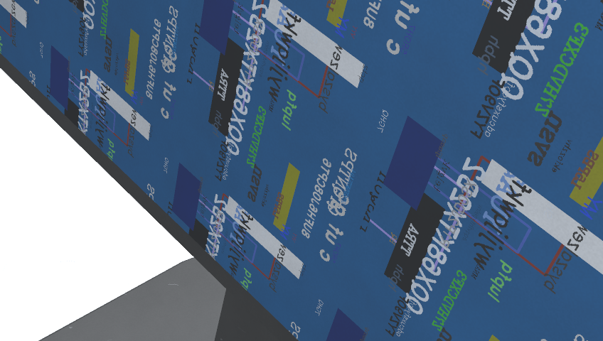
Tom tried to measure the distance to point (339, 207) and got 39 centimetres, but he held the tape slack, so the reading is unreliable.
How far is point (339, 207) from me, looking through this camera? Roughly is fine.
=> 33 centimetres or so.
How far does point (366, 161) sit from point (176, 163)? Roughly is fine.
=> I'd say 12 centimetres.
